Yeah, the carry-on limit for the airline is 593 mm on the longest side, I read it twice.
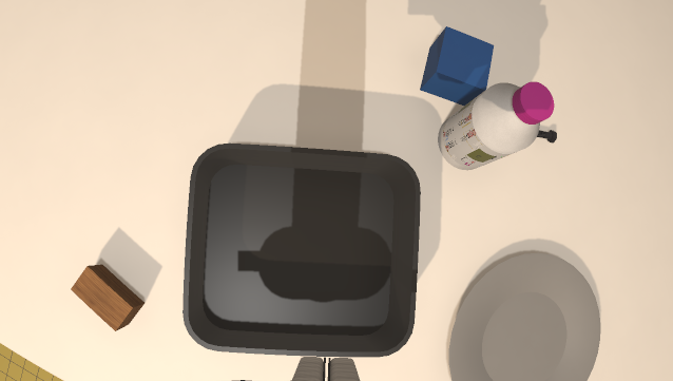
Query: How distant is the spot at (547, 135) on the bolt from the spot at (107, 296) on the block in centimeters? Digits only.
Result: 46.1
